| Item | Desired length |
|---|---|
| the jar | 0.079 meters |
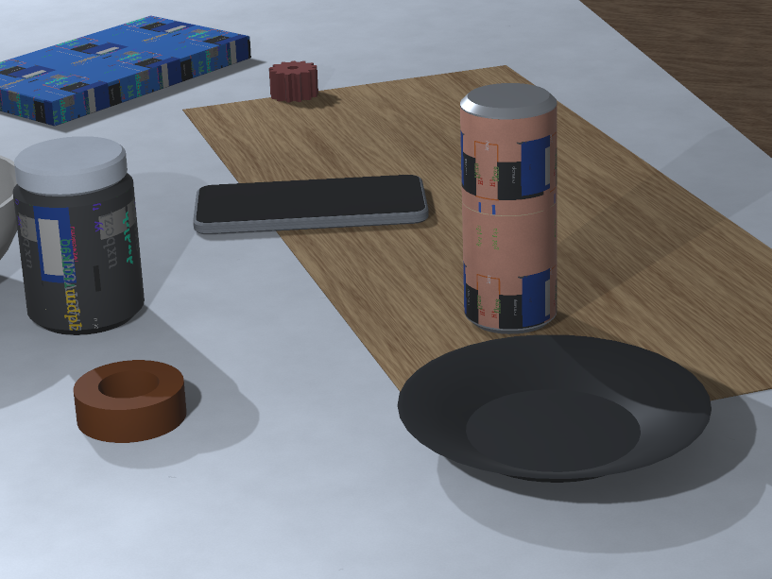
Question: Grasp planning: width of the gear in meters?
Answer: 0.038

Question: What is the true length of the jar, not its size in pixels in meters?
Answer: 0.116

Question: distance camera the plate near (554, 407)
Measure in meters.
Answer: 0.928

